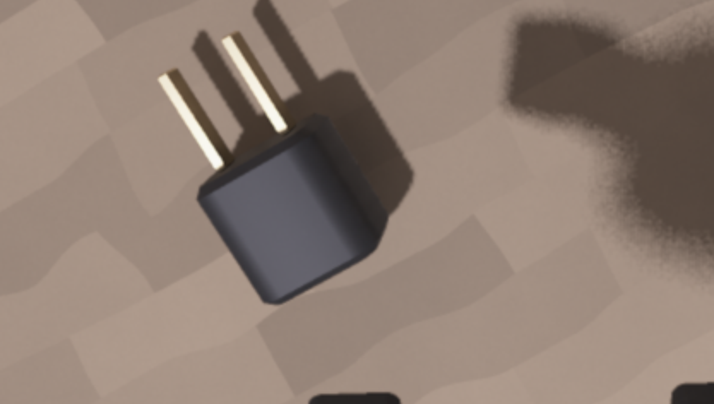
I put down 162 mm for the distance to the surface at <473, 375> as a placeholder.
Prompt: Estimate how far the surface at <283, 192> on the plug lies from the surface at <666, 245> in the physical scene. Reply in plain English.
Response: About 69 mm, straight-line.

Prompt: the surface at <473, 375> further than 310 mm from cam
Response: no

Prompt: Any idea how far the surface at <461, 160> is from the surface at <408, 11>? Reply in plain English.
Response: roughly 28 mm

